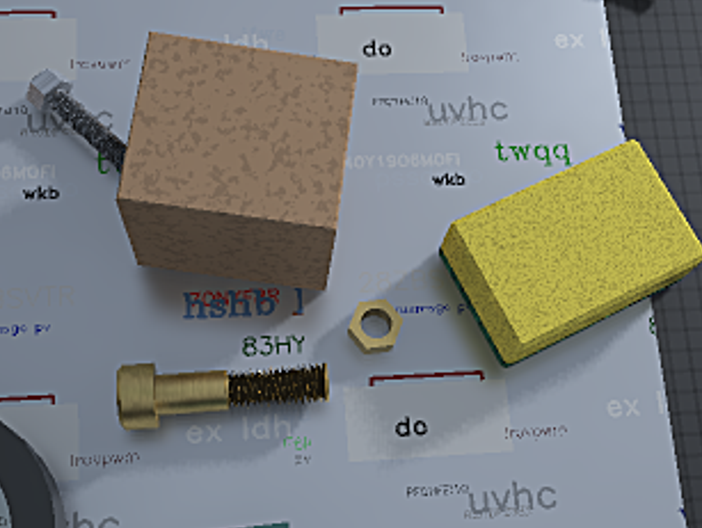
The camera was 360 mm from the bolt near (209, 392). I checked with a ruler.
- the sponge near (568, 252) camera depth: 376 mm
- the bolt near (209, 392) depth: 360 mm
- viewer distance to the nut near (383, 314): 388 mm
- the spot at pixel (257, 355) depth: 384 mm
